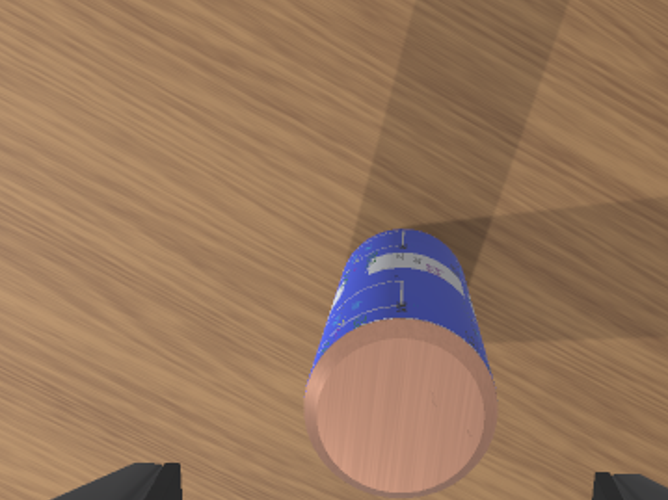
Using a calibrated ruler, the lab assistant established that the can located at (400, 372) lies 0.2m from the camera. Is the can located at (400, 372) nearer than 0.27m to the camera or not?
Yep
